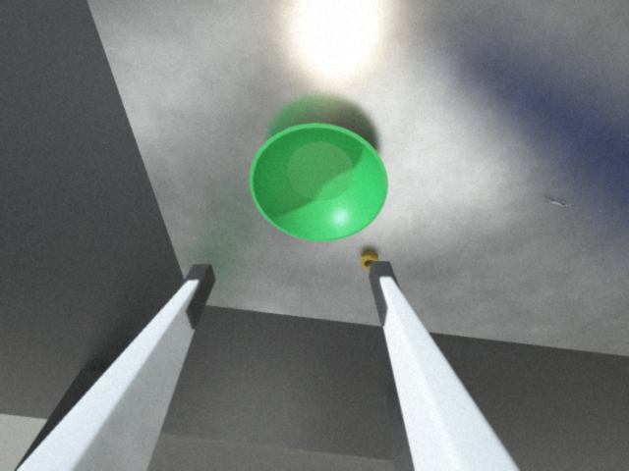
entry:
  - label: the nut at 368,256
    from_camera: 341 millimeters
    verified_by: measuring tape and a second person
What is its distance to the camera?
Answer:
You said it's 341 millimeters.
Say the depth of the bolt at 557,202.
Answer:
277 millimeters.
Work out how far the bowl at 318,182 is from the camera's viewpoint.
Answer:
282 millimeters.
